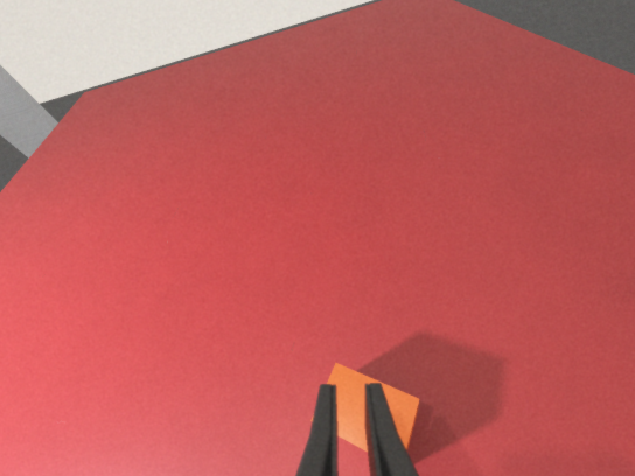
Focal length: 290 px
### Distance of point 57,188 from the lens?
approx. 0.482 m

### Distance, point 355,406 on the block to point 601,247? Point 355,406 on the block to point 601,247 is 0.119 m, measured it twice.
0.119 m

